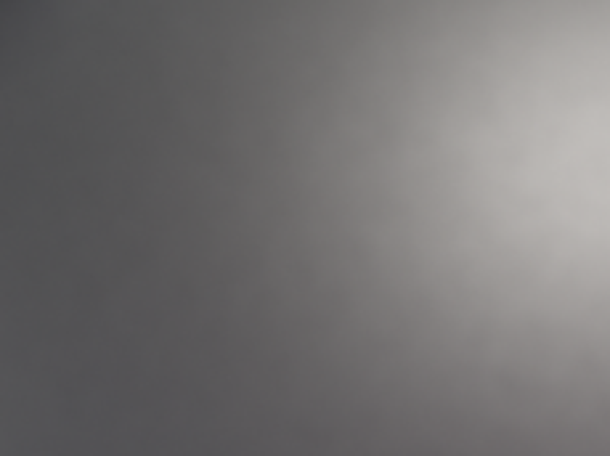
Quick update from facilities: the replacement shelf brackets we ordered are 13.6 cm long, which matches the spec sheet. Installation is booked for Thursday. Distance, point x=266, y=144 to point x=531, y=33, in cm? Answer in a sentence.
Point x=266, y=144 and point x=531, y=33 are 9 cm apart.

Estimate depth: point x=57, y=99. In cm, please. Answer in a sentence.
Measured from the camera, point x=57, y=99 is 27.5 cm away.

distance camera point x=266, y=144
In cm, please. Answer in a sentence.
In camera coordinates, point x=266, y=144 has a depth of 28.5 cm.

